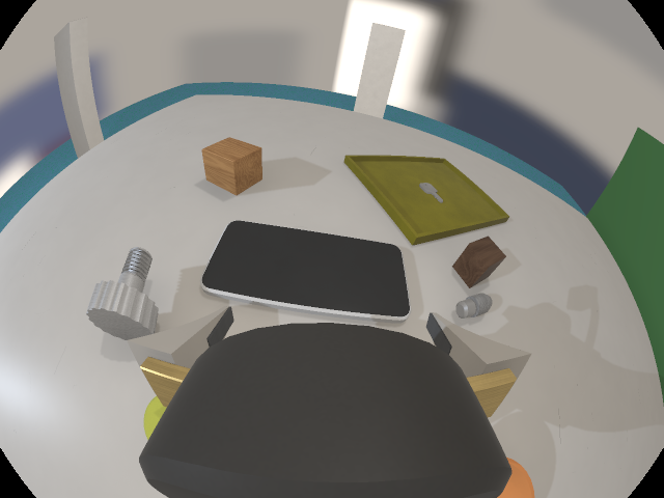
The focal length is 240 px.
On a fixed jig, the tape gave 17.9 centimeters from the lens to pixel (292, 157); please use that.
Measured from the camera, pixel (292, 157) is 17.9 centimeters away.
